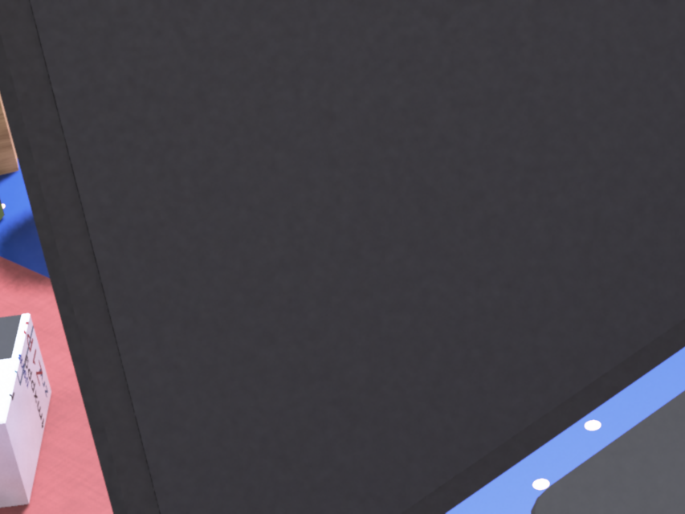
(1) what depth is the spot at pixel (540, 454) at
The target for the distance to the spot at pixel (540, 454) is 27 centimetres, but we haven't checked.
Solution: 84 centimetres
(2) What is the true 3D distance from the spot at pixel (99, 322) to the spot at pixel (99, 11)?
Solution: 7.9 centimetres
